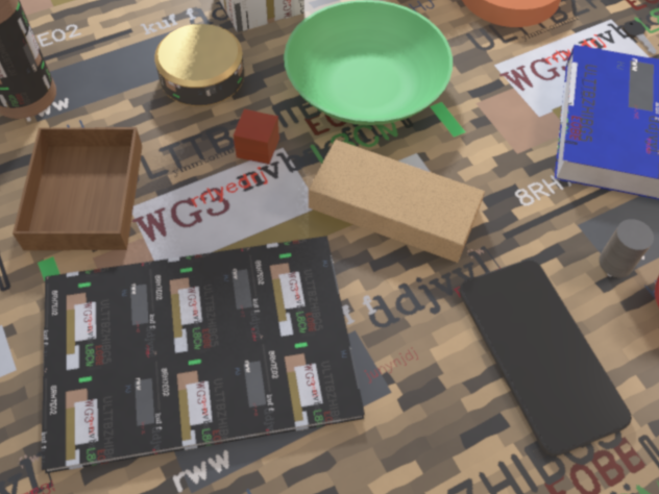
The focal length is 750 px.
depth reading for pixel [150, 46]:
776 mm.
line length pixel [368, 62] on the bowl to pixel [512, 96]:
149 mm.
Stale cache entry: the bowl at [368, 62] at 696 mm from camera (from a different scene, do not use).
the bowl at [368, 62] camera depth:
764 mm.
